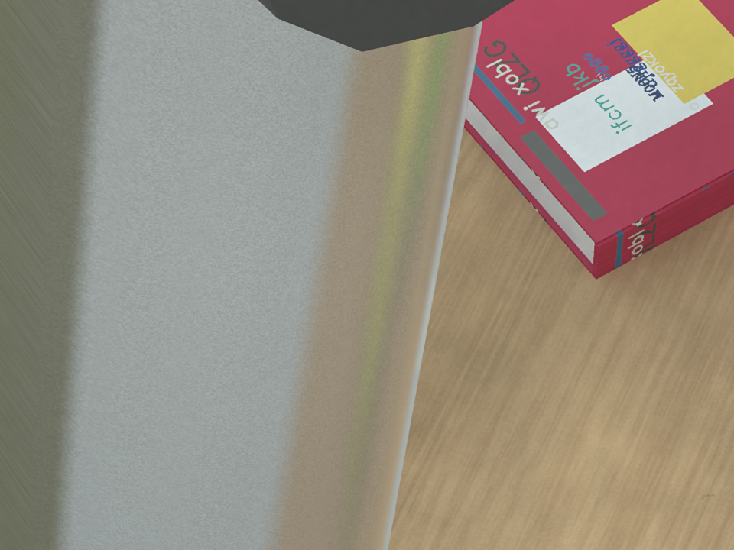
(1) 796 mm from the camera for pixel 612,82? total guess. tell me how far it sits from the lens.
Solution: 1066 mm
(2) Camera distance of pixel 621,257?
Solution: 1043 mm
